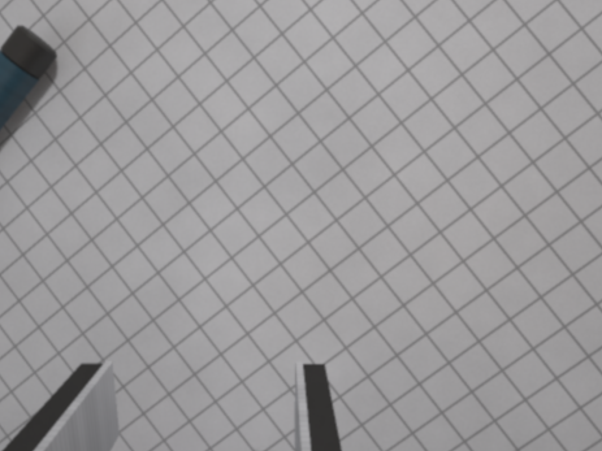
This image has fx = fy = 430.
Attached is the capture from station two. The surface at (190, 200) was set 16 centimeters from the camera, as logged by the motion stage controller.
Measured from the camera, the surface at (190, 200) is 16 centimeters away.
